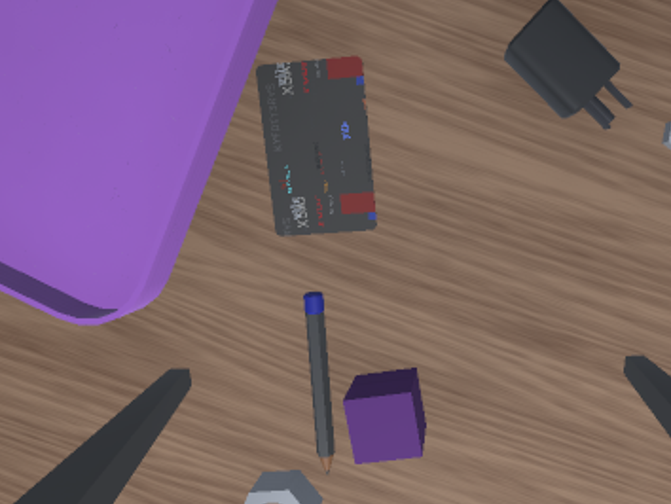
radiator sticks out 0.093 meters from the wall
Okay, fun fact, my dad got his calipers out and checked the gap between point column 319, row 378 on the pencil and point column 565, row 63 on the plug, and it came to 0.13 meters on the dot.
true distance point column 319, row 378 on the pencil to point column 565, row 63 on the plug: 0.13 meters
